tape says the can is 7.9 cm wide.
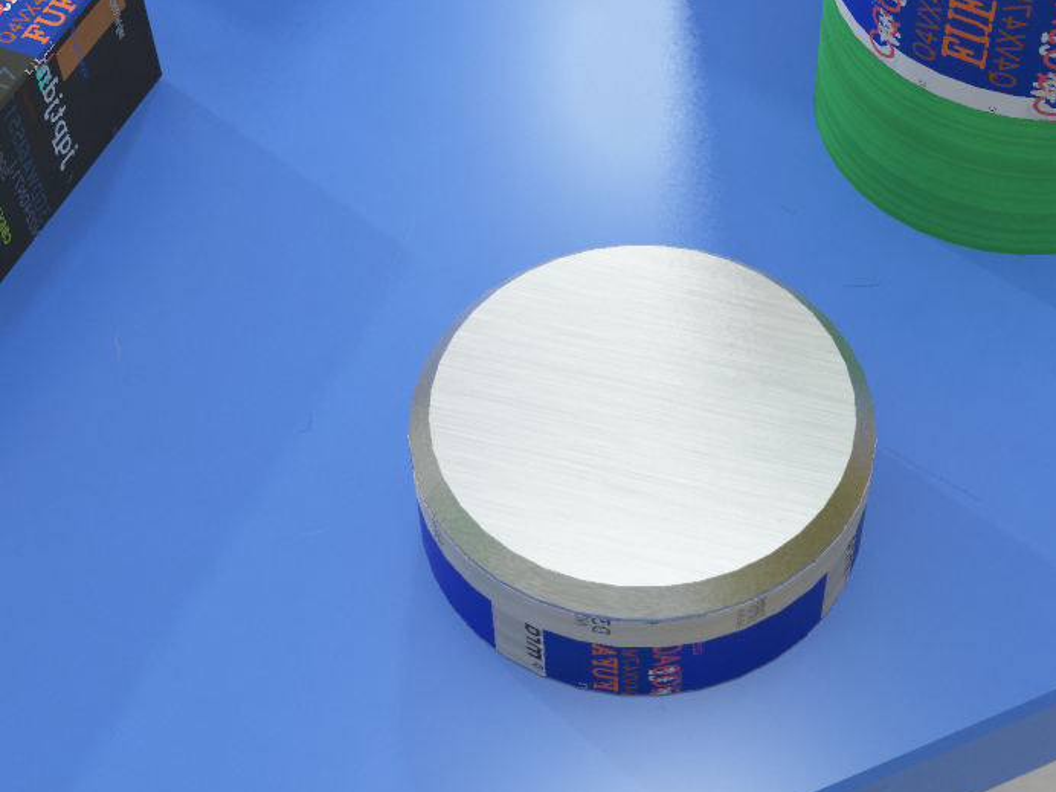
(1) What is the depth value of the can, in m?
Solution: 0.358 meters
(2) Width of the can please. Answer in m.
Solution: 0.079 meters
